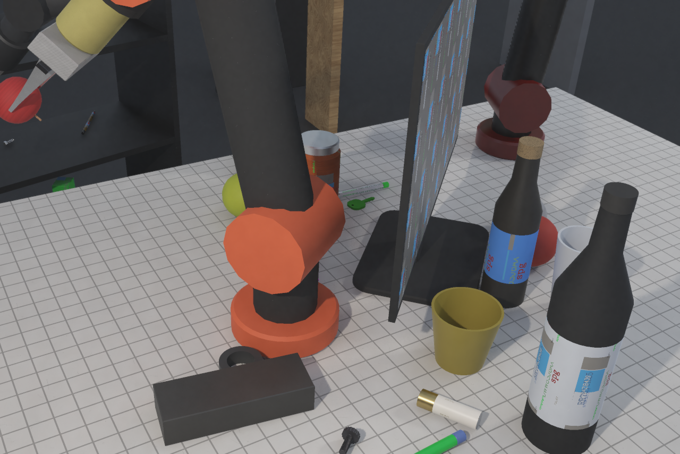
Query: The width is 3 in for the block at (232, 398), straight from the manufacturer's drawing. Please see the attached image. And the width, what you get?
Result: 3 in
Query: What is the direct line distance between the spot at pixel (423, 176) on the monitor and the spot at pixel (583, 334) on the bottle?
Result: 11.7 in
